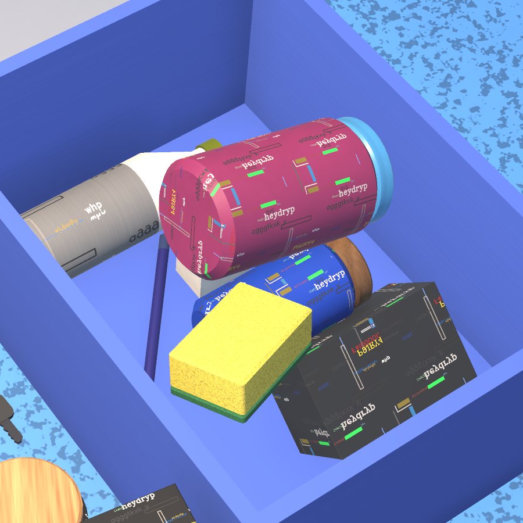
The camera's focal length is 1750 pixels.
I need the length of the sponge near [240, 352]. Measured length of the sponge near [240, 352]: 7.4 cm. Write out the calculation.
Actual span = 7.4 cm (from the question)
There's nothing to calculate: the length is 7.4 cm.
